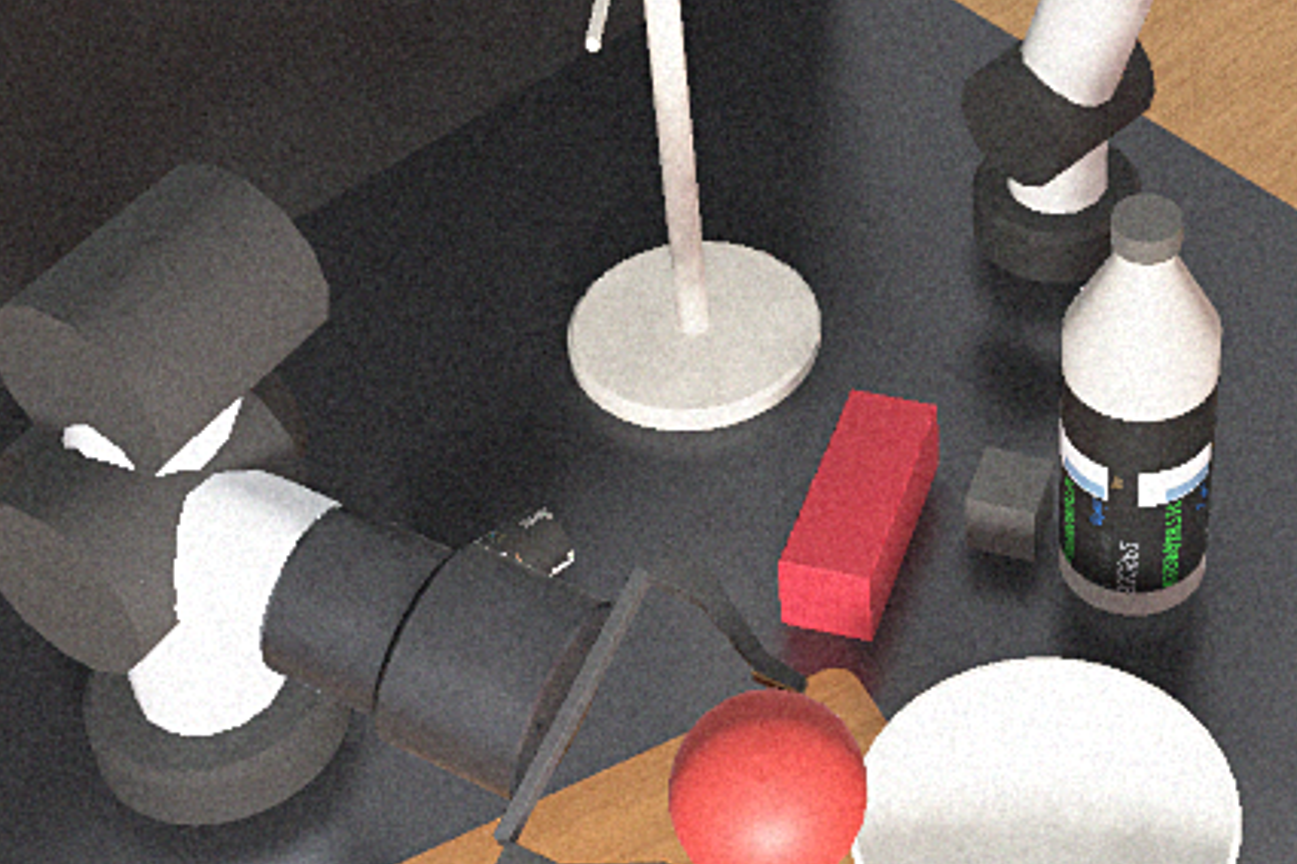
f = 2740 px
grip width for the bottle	66 mm
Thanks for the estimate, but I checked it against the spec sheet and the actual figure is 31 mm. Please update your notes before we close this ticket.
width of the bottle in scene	31 mm
